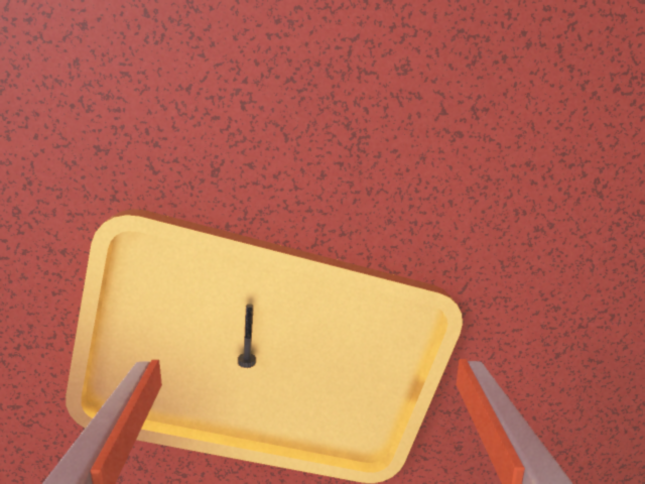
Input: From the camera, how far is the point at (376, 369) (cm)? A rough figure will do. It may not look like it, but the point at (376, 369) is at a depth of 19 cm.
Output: 19 cm
